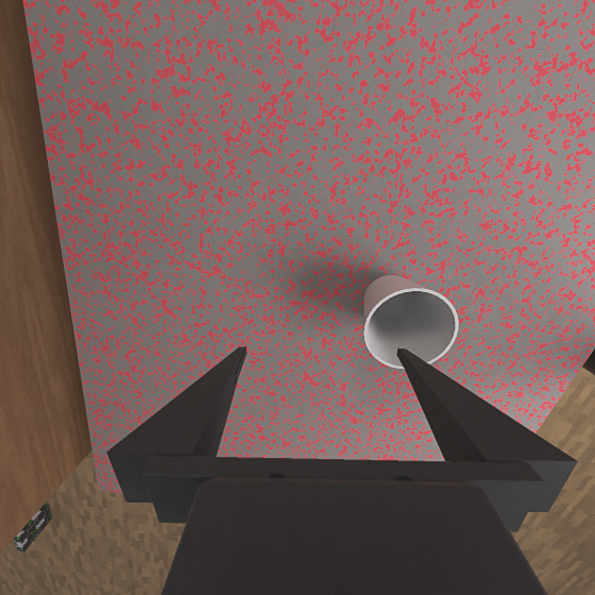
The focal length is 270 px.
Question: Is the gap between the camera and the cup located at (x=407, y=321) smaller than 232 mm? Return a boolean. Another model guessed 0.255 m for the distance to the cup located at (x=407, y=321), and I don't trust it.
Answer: False

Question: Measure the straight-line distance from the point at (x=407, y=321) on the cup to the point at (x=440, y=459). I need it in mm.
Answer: 275 mm

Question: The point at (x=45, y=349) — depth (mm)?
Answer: 443 mm

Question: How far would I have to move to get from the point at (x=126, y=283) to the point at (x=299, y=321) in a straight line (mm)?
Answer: 238 mm

